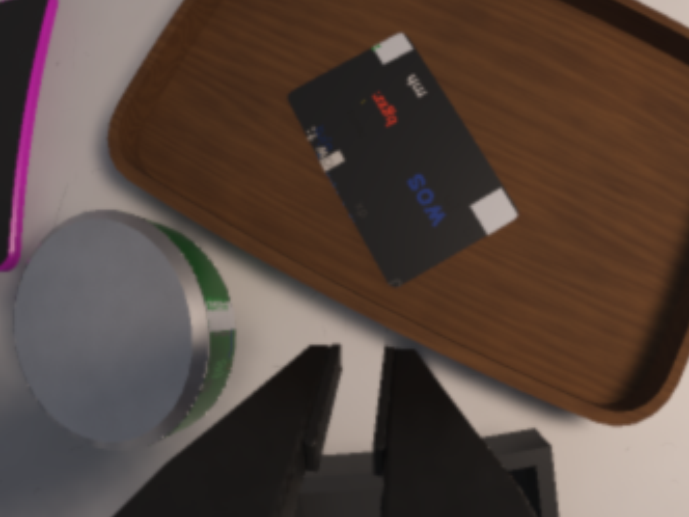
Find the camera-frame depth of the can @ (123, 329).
17.2 cm
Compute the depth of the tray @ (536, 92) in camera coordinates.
19.1 cm
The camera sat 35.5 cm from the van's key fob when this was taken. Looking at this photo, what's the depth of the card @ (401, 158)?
19.6 cm
